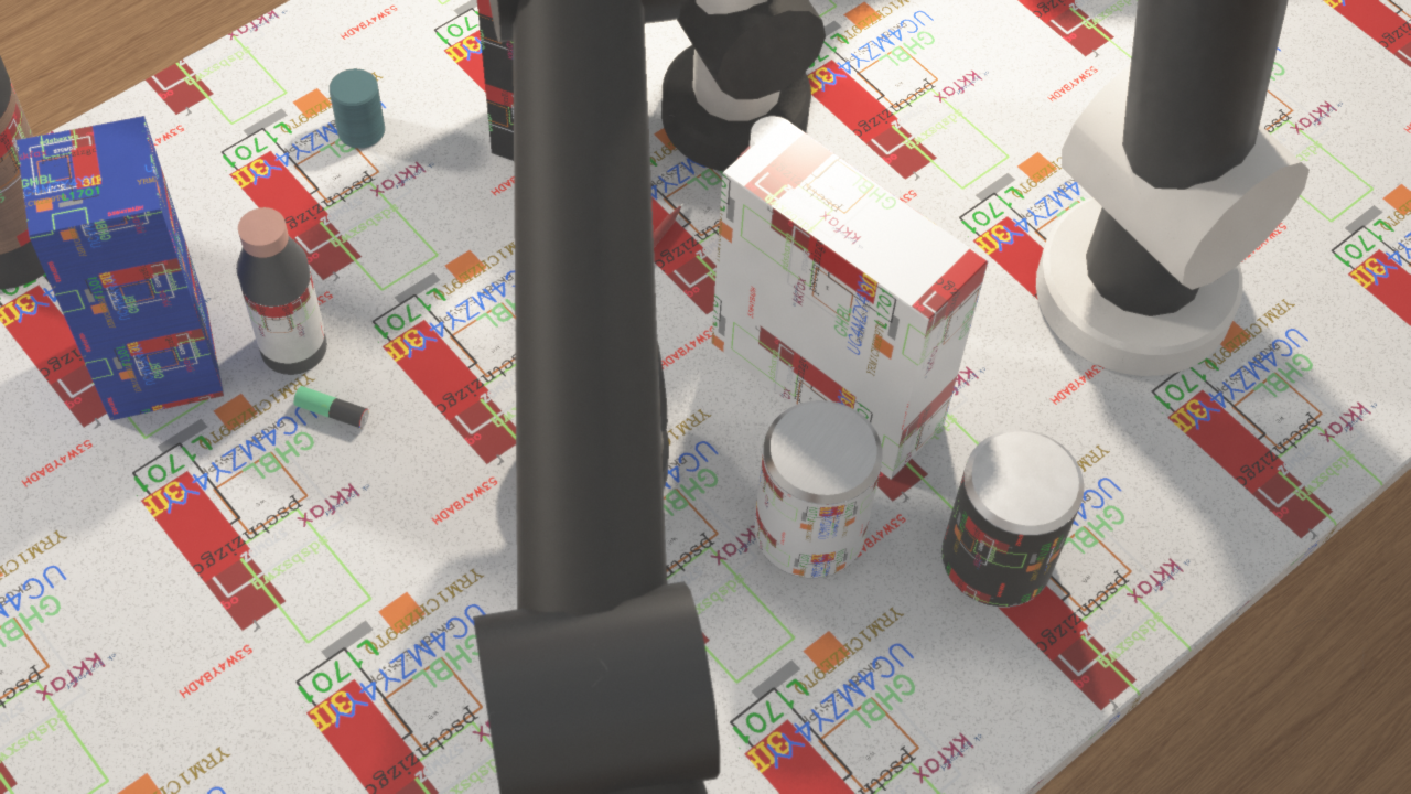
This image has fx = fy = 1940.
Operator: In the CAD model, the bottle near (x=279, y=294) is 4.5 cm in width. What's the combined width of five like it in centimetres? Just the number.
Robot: 22.5
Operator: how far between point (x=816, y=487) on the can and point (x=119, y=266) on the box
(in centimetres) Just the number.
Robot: 45
